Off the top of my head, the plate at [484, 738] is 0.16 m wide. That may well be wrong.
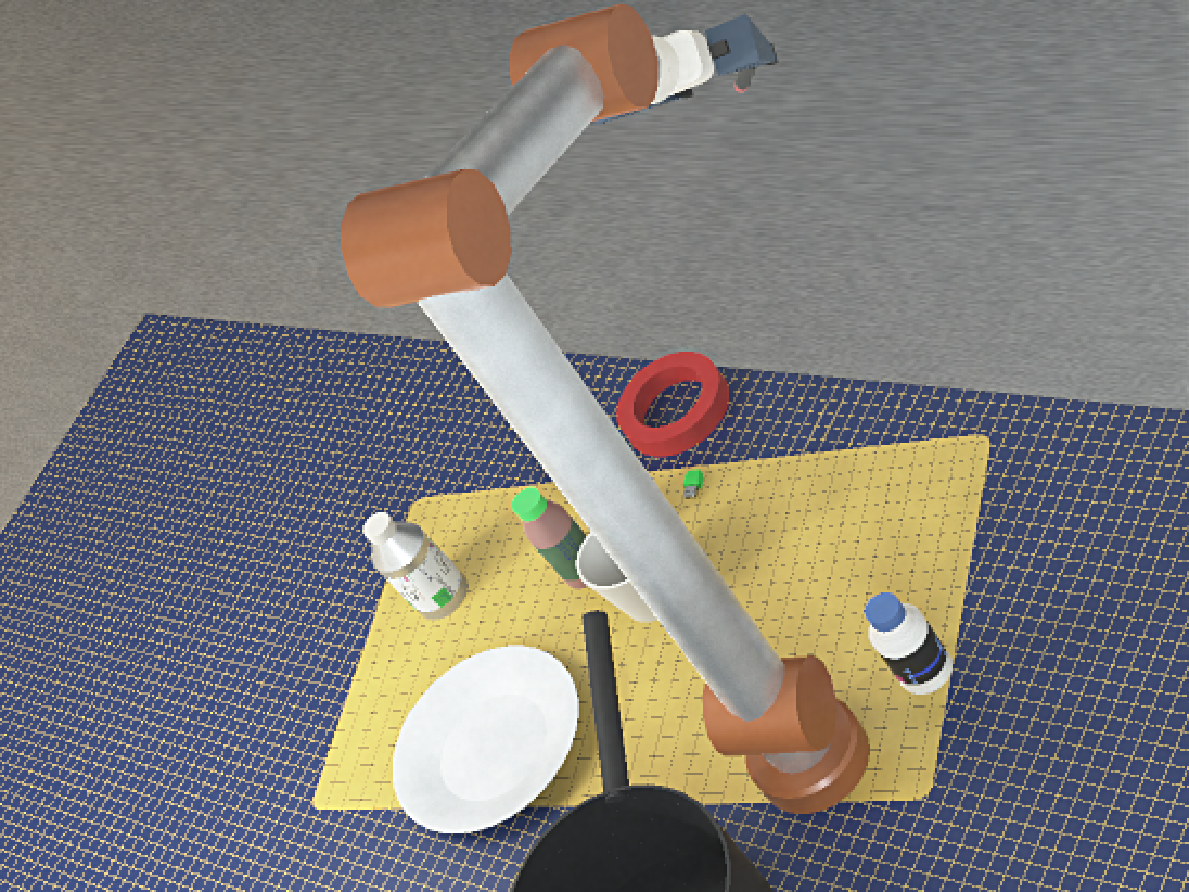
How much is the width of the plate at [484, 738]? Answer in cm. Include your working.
Depth ≈ 199.8 cm
Opposite edges: (409, 815), (561, 663)
Apparent span = sqrt((561 - 409)^2 + (815 - 663)^2) = 215 px
Focal length ≈ 2150 px
True span = depth * apparent span / focal length = 199.8 * 215 / 2150 = 20.0 cm
